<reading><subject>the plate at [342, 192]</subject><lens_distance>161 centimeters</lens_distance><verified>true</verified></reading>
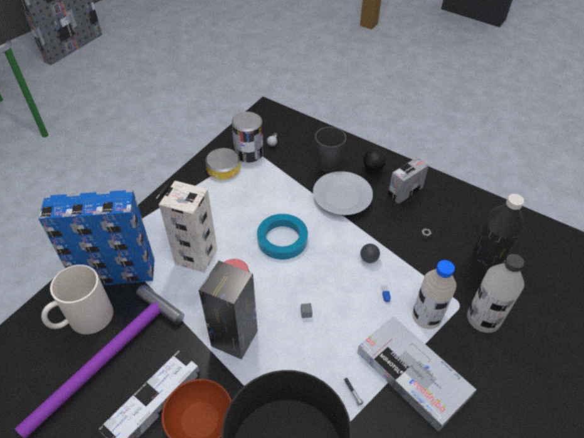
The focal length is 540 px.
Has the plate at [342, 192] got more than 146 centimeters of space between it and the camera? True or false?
True
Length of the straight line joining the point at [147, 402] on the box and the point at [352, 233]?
70 centimeters
